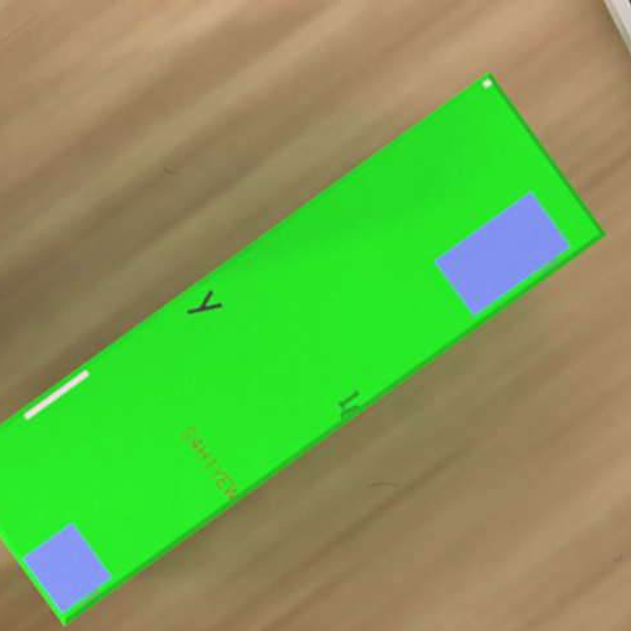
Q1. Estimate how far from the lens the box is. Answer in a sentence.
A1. I'd say 27.7 cm.

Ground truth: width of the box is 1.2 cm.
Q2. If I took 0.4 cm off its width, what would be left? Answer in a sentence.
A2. That comes to 0.8 cm.

